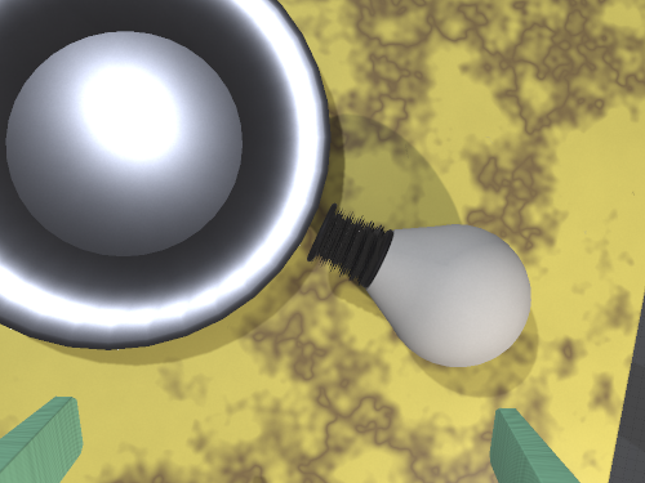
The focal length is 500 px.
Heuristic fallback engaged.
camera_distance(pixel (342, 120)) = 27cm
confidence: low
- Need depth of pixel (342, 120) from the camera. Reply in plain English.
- Pixel (342, 120) sits about 22.7cm away.
